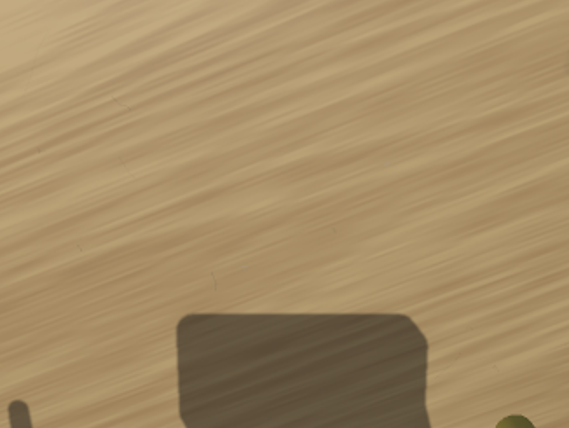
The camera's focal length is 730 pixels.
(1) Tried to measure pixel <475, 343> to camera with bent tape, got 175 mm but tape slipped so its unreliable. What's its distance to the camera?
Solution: 235 mm
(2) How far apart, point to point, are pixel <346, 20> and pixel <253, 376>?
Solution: 111 mm
